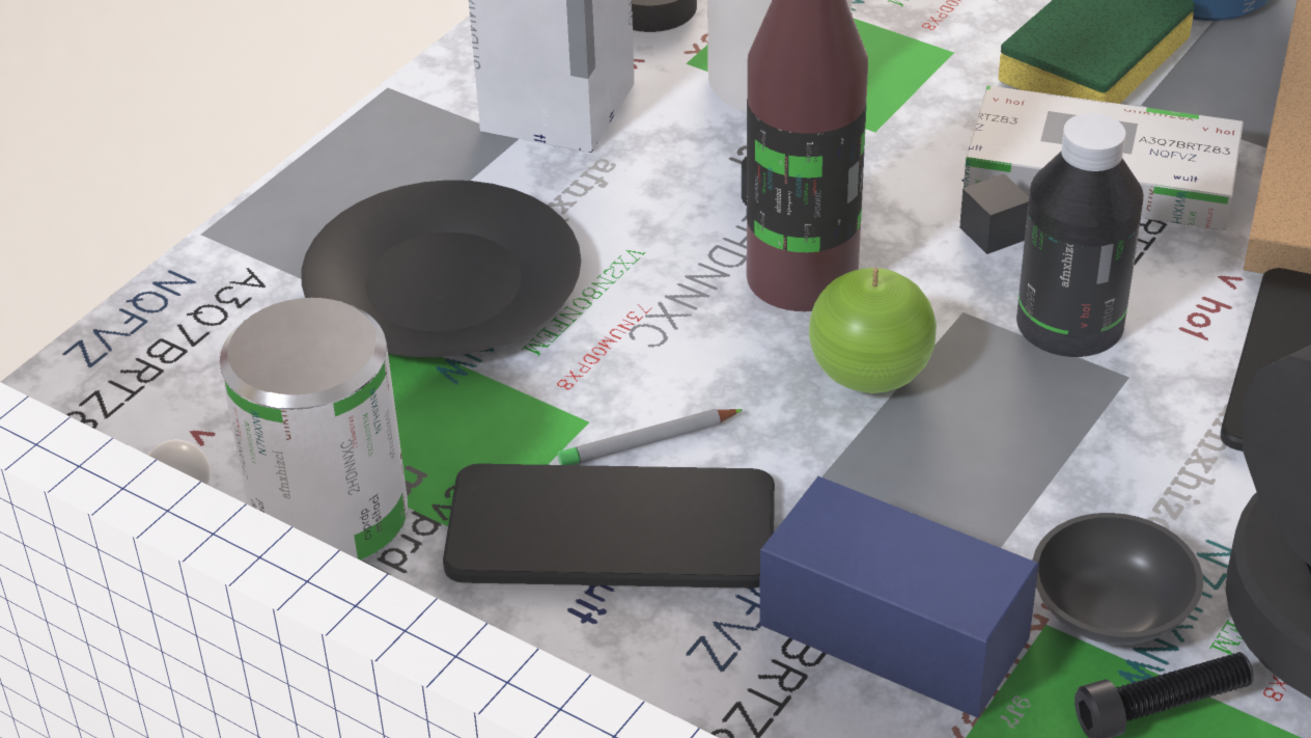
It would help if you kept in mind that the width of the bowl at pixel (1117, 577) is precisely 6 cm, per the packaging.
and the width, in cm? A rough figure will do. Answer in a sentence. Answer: The physical width of the bowl at pixel (1117, 577) comes out to 6 cm.
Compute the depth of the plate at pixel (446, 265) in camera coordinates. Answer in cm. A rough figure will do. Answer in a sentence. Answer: The scene depth at the plate at pixel (446, 265) is 101 cm.
